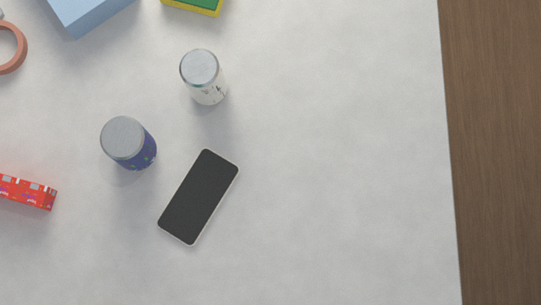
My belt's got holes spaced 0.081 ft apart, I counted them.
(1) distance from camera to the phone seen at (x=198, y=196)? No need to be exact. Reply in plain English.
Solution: Roughly 5 ft.
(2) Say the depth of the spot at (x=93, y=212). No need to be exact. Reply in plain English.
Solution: The depth is 5 ft.
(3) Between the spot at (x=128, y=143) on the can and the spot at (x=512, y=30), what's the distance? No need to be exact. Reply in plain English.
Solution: Somewhere around 5 ft.
